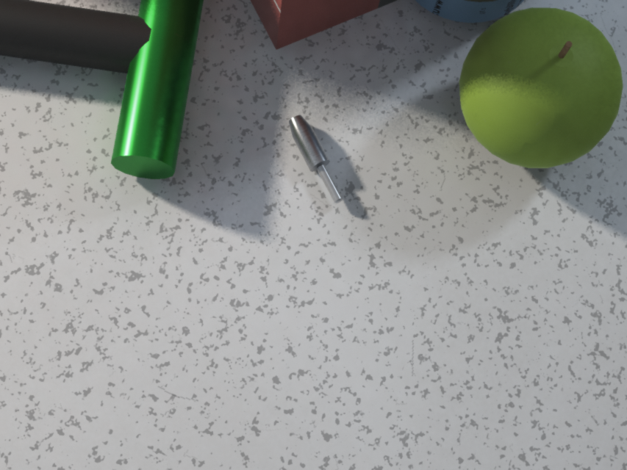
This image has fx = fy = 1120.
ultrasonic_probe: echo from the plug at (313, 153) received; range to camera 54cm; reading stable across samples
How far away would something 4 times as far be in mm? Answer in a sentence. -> Going by the figure you gave, it's 2160 millimetres.
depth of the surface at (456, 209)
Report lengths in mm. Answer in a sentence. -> Relative to the camera, the surface at (456, 209) sits at a depth of 549 millimetres.
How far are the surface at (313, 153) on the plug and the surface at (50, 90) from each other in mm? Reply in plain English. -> Straight-line distance, the surface at (313, 153) on the plug to the surface at (50, 90): 133 millimetres.
